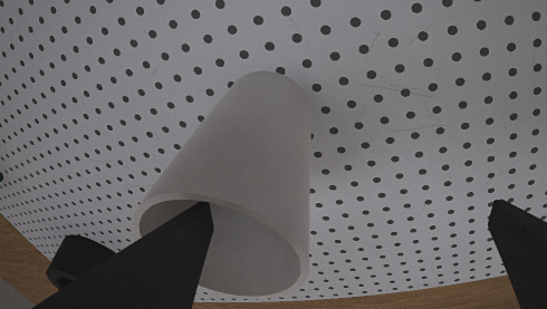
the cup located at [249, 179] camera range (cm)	11.8
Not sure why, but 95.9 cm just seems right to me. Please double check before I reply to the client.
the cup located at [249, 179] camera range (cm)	11.8
